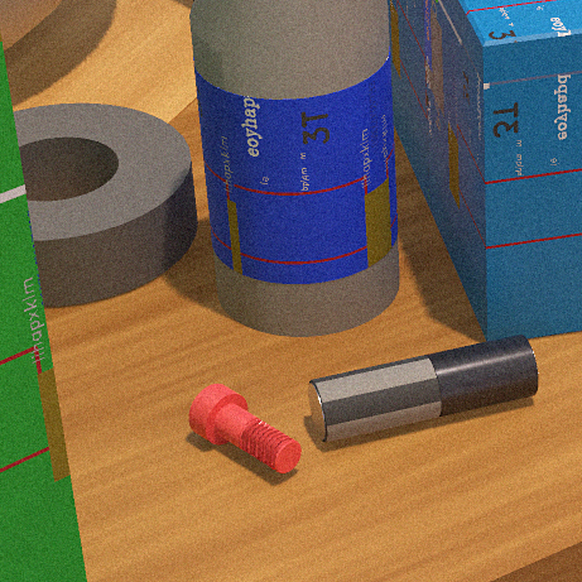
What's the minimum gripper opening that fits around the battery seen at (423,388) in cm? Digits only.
1.4
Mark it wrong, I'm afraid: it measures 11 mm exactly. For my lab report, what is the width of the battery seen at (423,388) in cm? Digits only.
1.1
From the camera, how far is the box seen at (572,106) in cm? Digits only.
38
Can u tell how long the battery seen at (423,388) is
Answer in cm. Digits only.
4
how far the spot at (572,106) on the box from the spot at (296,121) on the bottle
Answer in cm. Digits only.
4.8
